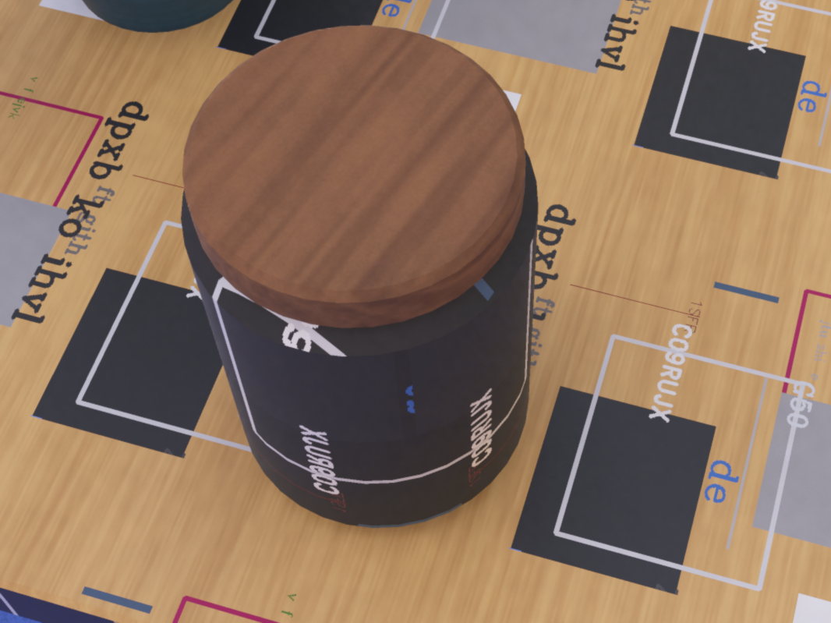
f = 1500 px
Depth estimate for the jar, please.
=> 13.1 inches.
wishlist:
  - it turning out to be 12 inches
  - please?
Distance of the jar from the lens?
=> 13.1 inches.
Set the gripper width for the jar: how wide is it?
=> 3.2 inches.
